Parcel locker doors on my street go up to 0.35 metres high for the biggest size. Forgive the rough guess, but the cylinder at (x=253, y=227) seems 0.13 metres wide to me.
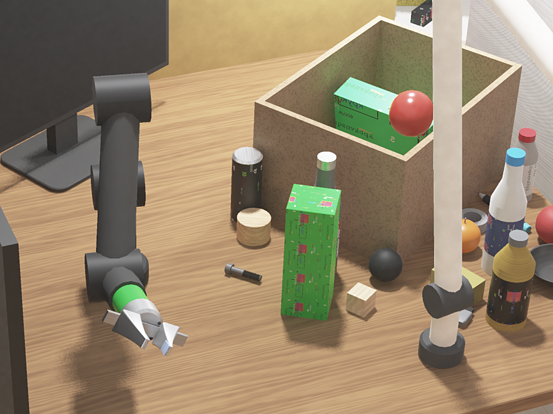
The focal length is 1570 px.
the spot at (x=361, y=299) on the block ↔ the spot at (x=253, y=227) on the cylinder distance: 0.25 metres.
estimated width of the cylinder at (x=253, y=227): 0.06 metres.
